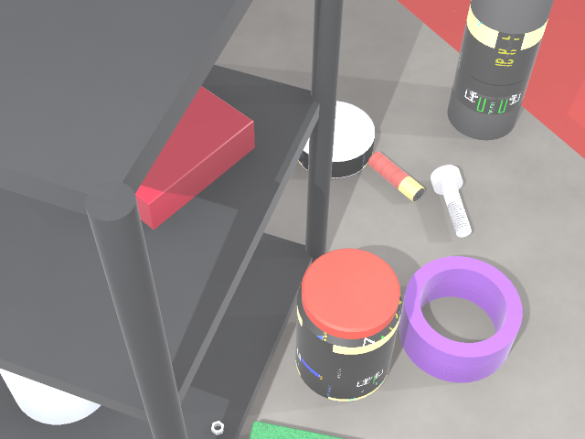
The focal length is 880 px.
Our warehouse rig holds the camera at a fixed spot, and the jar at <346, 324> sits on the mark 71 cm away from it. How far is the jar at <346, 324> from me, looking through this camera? 71 cm
